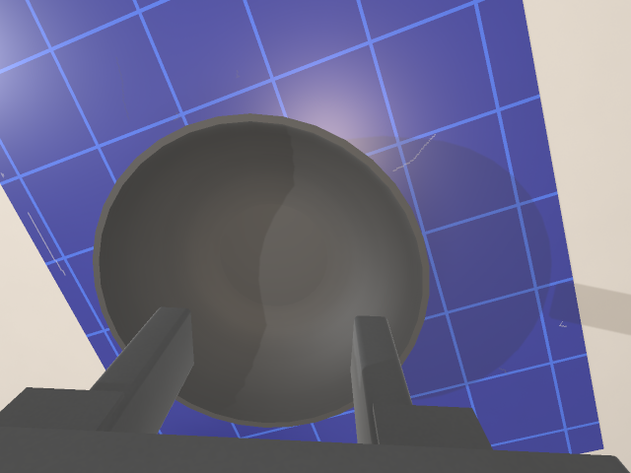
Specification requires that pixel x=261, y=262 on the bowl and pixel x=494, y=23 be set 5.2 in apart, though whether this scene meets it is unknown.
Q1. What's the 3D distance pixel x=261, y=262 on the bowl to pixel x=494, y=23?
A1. 6.5 in

